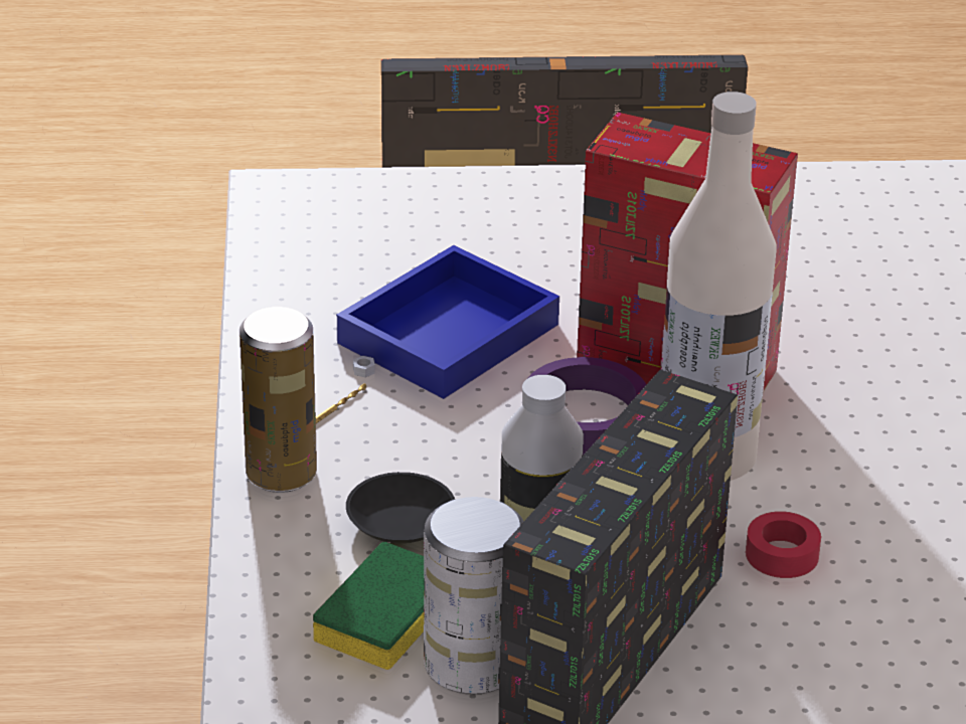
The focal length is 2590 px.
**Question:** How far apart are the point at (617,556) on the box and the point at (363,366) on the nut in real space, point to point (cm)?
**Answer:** The segment joining the point at (617,556) on the box and the point at (363,366) on the nut has a length of 45 centimeters.

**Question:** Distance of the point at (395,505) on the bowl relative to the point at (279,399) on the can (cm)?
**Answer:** In the real scene, the point at (279,399) on the can and the point at (395,505) on the bowl are separated by 12 centimeters, point to point.

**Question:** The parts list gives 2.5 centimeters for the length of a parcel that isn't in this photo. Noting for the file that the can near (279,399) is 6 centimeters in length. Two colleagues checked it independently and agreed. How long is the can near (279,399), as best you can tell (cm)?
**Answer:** The span of the can near (279,399) along its longest direction is 6 centimeters.

